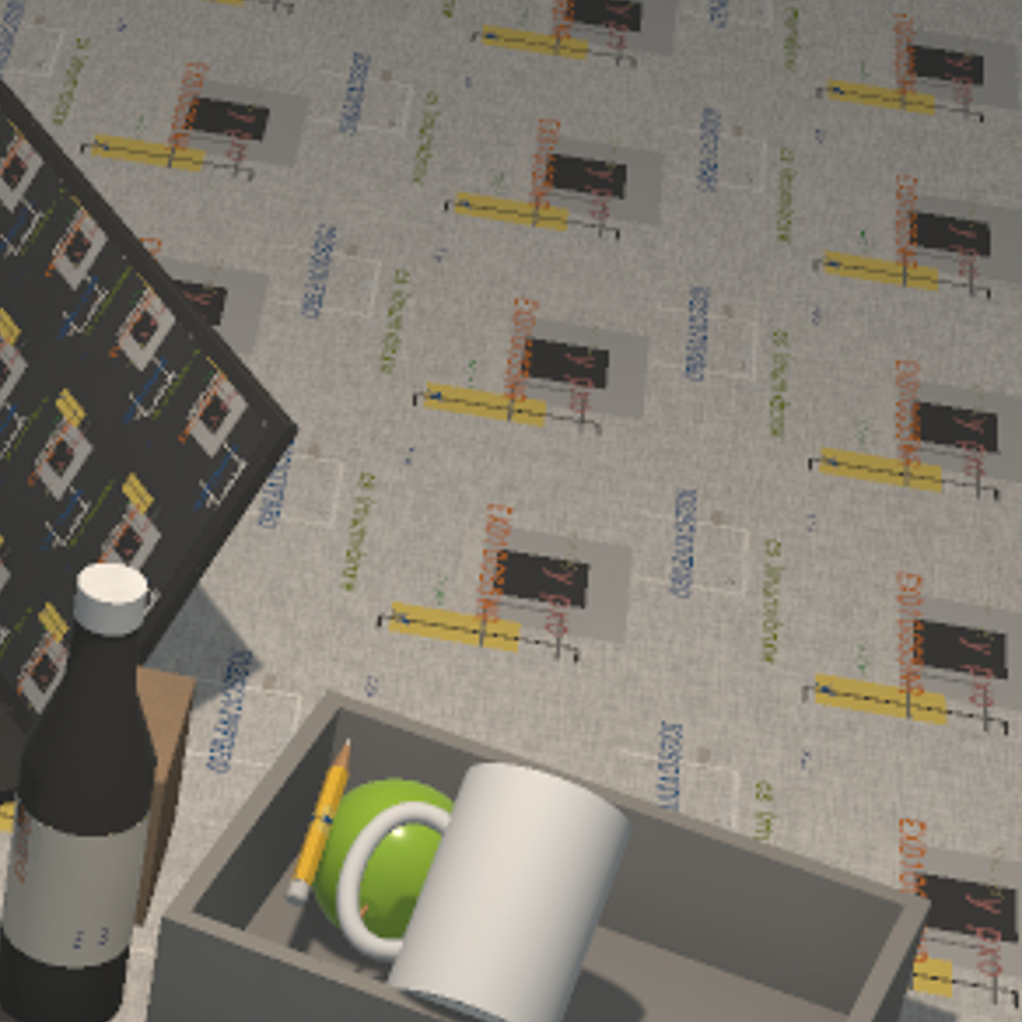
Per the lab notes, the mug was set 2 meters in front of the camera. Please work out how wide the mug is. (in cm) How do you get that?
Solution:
Distance = 200.0 cm (as stated)
Edges: (357, 838), (593, 925)
Span in pixels = √((593 - 357)² + (925 - 838)²) = 252 px
Focal length ≈ 4450 px
True span = distance · span in pixels / focal length = 200.0 · 252 / 4450 = 11.3 cm
